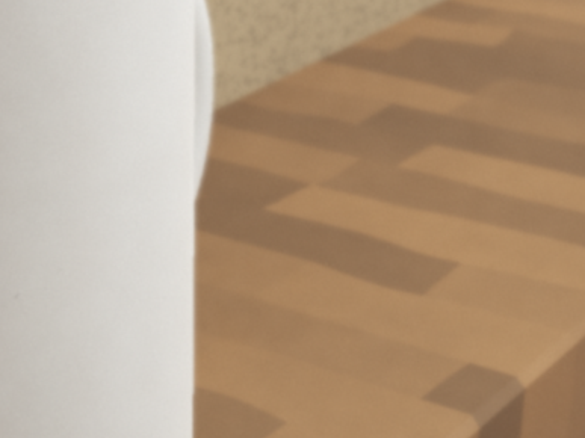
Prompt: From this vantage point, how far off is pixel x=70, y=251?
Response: About 0.248 meters.

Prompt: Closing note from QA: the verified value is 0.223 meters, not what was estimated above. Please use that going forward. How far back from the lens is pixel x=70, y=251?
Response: 0.223 meters.

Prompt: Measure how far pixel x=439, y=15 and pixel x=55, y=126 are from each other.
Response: About 0.312 meters.

